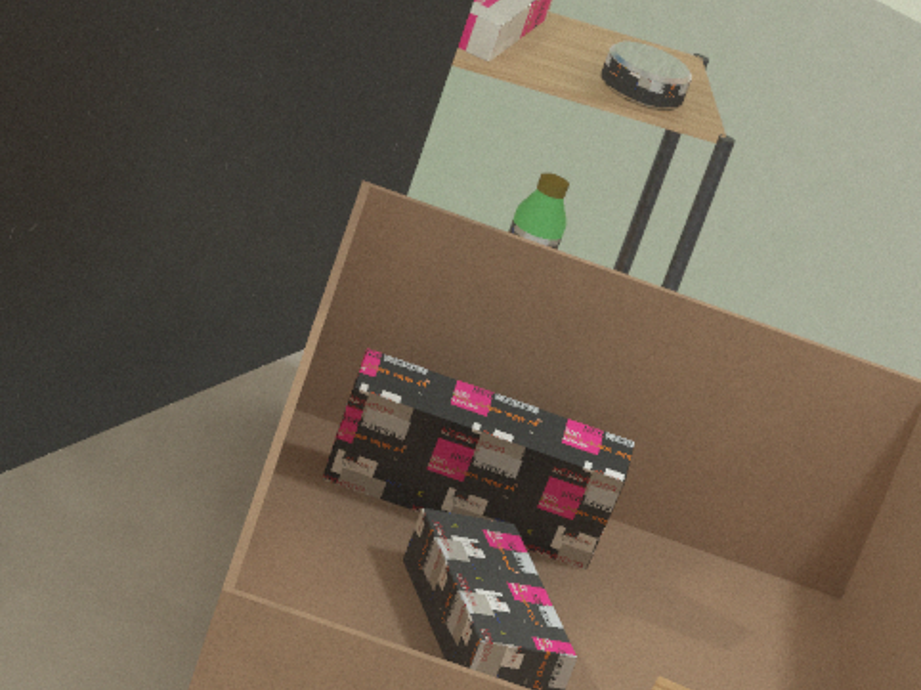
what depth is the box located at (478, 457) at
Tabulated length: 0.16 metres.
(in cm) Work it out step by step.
Physical size ~ 16.0 cm (your figure)
Endpoints: (345, 413), (612, 507)
Size in pixels = sqrt((612 - 345)**2 + (507 - 413)**2) = 283 px
Focal length ~ 3930 px
Depth = focal length * physical size / size in pixels = 3930 * 16.0 / 283 = 222.2 cm
